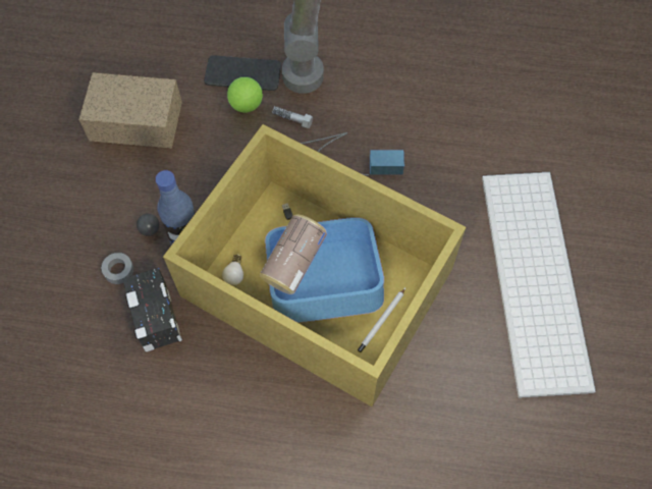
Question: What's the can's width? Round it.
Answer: My estimate is 6 cm.

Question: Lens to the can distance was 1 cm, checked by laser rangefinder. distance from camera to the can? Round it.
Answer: About 135 cm, going by the photo. Is 1 cm a typo?

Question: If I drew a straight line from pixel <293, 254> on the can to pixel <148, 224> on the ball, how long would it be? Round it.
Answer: It comes to 33 cm.

